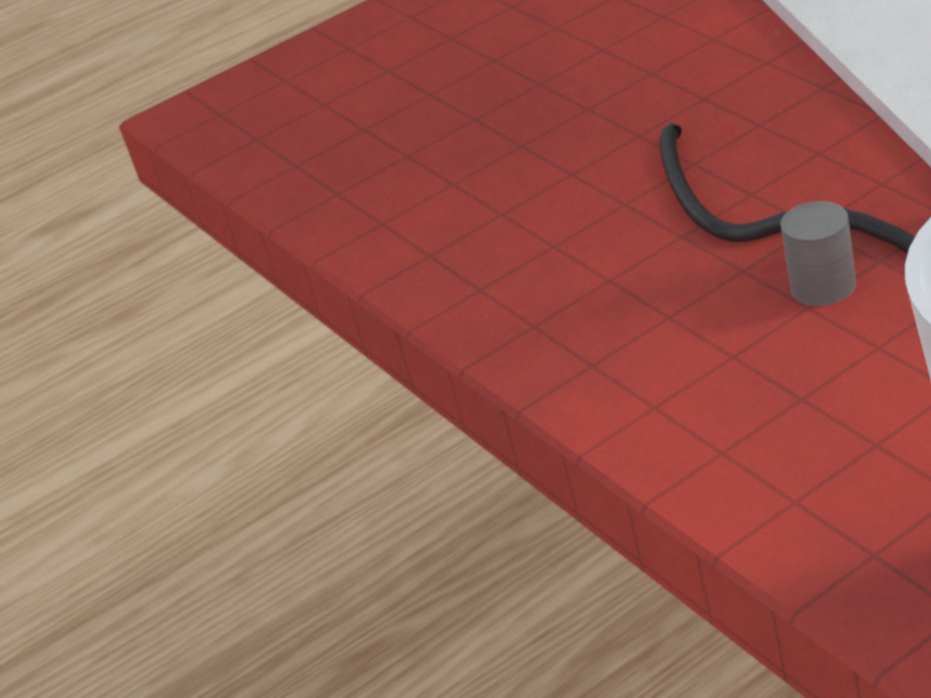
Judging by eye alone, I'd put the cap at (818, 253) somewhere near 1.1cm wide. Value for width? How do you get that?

Depth ≈ 56.7 cm
Edges: (785, 258), (851, 248)
Size in the image = √((851 − 785)² + (258 − 248)²) = 67 px
Focal length ≈ 1940 px
True size = depth × size in the image ÷ focal length = 56.7 × 67 ÷ 1940 = 2.0 cm
